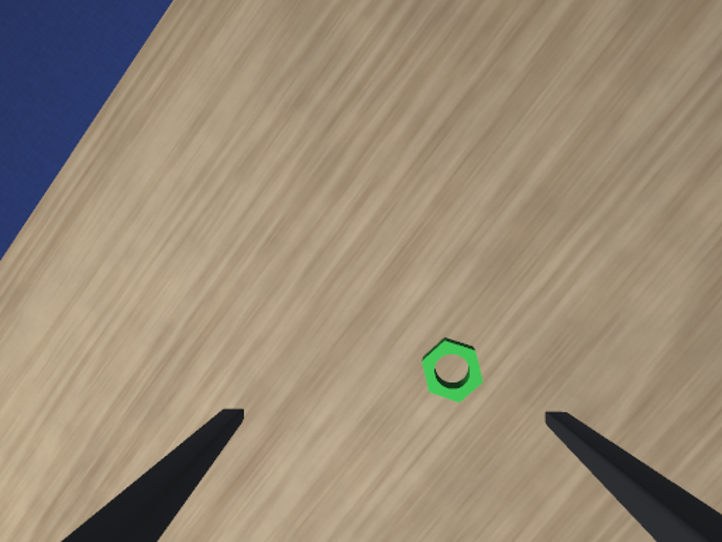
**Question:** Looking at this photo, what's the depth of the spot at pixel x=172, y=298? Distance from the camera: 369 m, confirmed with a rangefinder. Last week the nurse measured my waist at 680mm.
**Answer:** Roughly 369mm. The 369 m figure must have the wrong number or unit.

